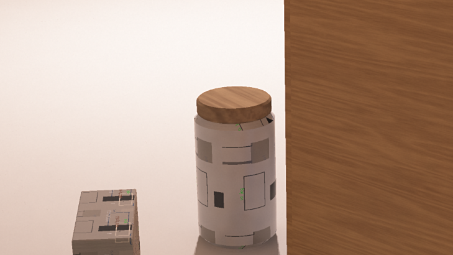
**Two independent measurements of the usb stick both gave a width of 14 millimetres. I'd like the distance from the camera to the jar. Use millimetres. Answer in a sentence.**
The depth of the jar is 1130 millimetres.

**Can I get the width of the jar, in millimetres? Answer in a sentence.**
Width-wise, the jar comes in at 75 millimetres.

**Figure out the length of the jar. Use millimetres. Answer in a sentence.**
Along its longest axis, the jar measures 154 millimetres.

